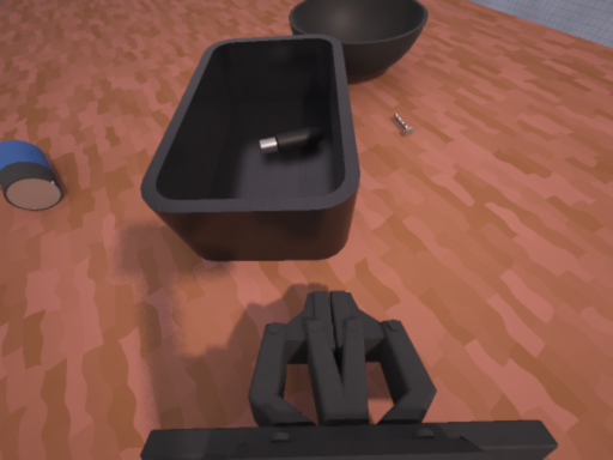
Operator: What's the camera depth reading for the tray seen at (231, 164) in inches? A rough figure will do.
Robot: 7 inches
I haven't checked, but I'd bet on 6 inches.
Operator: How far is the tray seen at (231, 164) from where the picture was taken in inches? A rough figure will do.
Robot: 7 inches
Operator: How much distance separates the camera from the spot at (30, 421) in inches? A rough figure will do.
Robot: 4 inches
